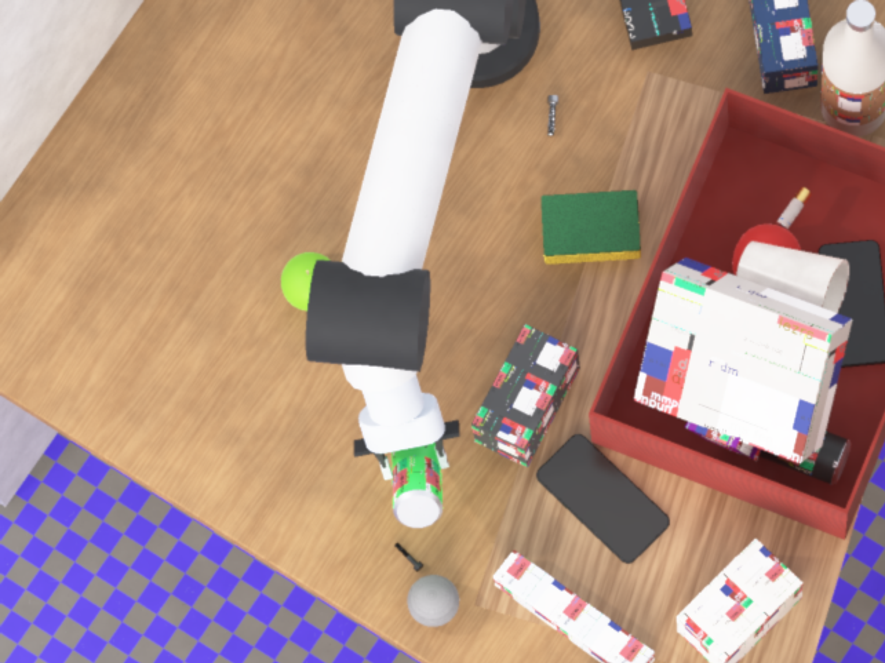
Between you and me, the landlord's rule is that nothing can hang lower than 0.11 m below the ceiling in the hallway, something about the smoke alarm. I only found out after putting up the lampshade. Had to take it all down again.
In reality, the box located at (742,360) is 0.21 m wide.
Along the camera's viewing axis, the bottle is 5.16 m out.
